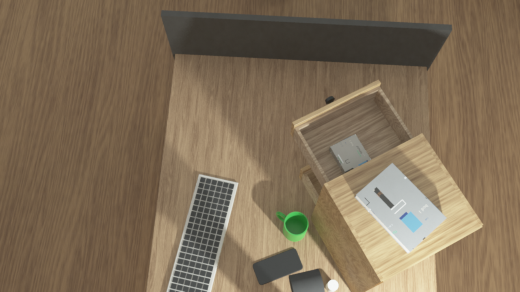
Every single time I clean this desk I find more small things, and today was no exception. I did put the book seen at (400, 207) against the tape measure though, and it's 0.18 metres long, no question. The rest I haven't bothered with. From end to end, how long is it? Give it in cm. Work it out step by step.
Real span = 18.0 cm (your figure)
Answer: 18.0 cm
